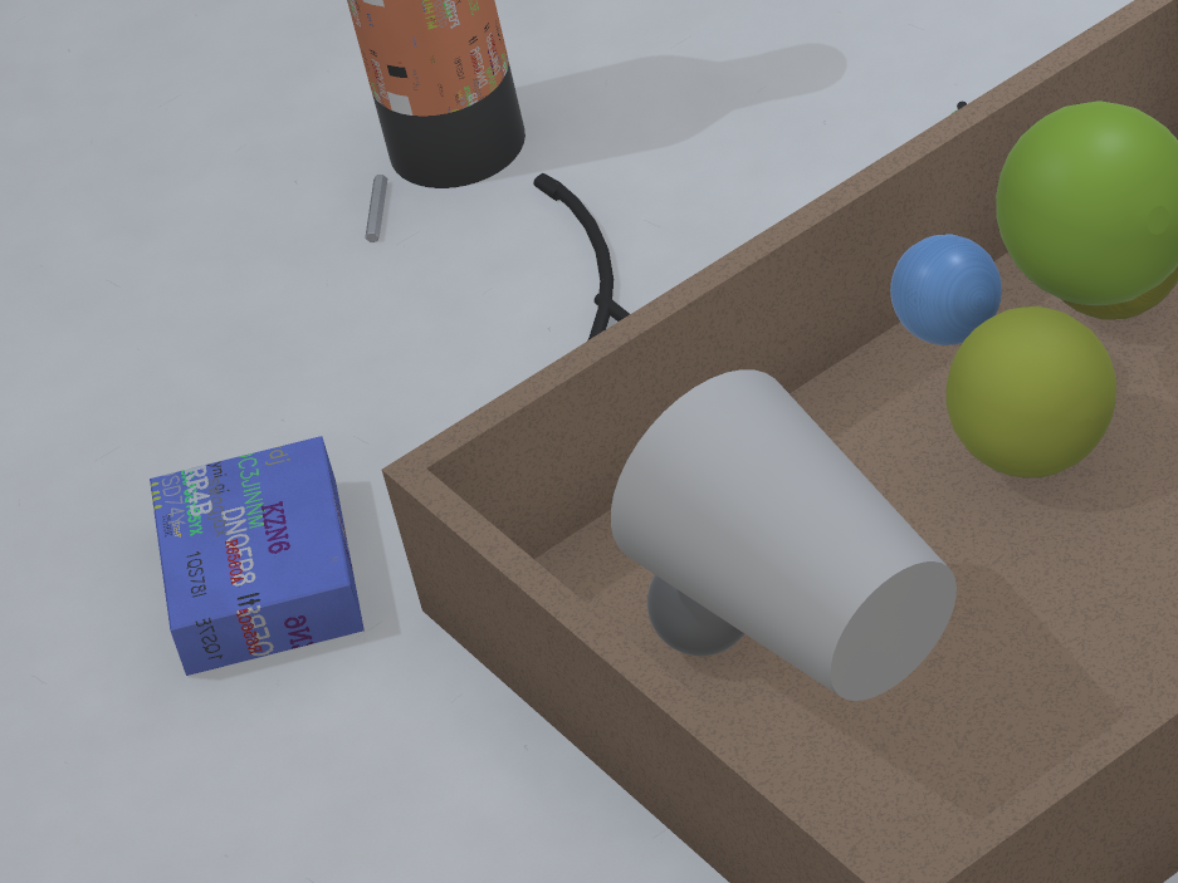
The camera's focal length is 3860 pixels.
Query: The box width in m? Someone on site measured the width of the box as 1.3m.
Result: It looks closer to 0.07m, so I'd double-check that 1.3m.
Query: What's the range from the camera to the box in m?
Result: 1.46m
